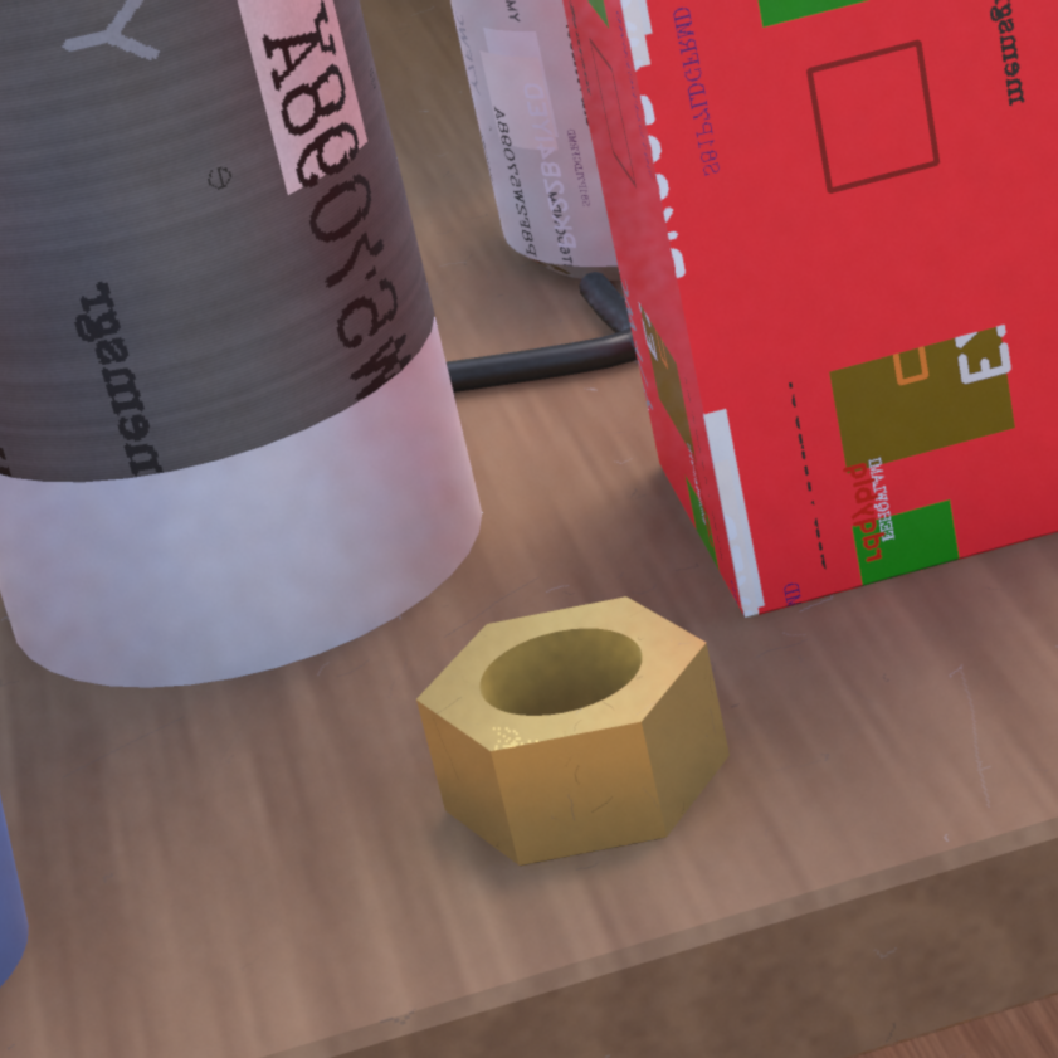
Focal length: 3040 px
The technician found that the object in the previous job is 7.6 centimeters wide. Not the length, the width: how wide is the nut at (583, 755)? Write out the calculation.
Depth ~ 45.7 cm
Edge pixels: (432, 759), (717, 703)
Apparent size = sqrt((717 - 432)**2 + (759 - 703)**2) = 290 px
Real size = depth * apparent size / focal length = 45.7 * 290 / 3040 = 4.4 cm
